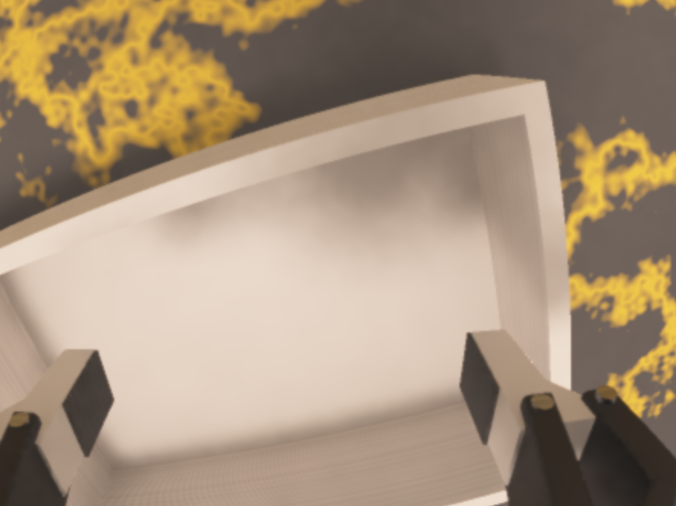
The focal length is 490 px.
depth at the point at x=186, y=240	7.1 inches
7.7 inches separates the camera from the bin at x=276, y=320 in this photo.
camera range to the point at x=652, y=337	8.3 inches
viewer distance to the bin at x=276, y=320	7.7 inches
